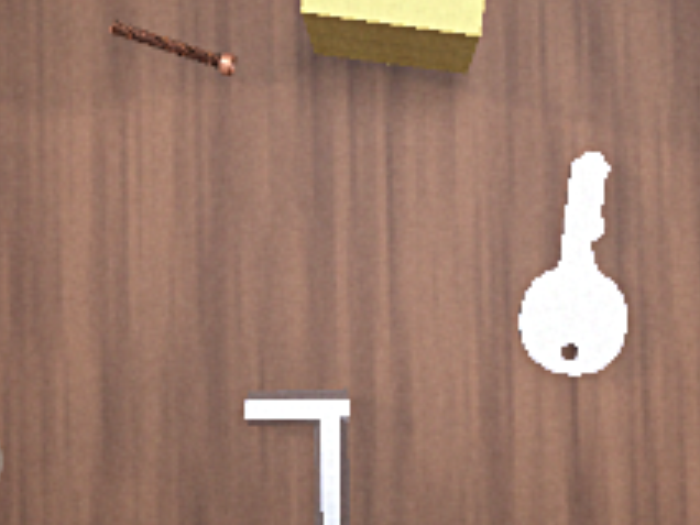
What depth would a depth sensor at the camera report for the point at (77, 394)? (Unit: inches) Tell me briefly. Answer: Roughly 8.8 inches.
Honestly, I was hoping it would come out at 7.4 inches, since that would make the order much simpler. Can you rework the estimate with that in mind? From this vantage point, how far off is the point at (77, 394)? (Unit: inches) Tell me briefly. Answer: Estimated at 8.8 inches.
